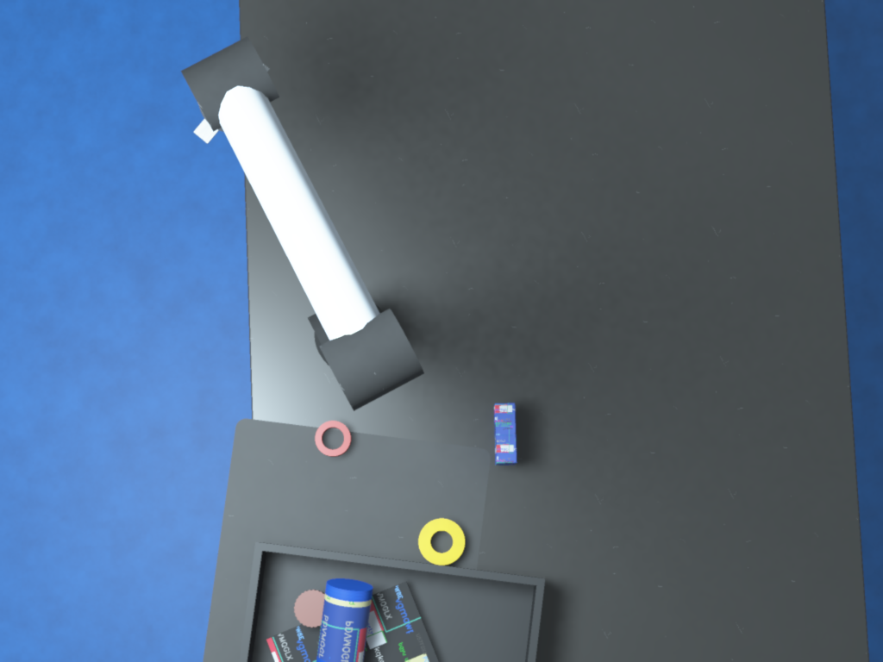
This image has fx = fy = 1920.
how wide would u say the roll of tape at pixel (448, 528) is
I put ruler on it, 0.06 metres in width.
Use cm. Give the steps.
Real size ≈ 6.0 cm (from the question)
No estimate is needed, so the answer is 6.0 cm.
